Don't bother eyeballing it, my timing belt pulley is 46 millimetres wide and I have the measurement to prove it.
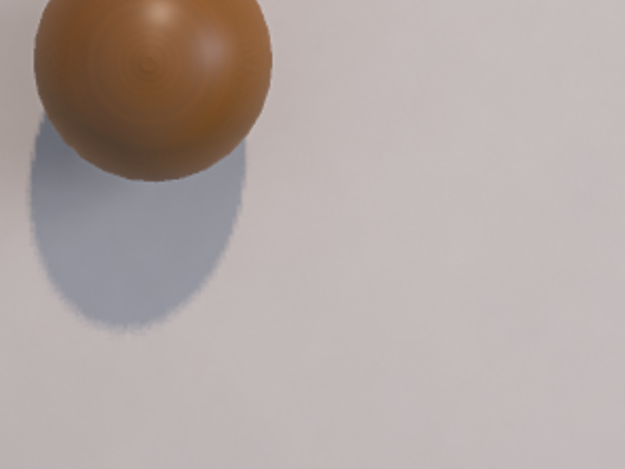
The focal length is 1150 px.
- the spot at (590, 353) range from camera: 229 millimetres.
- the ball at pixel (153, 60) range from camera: 173 millimetres.
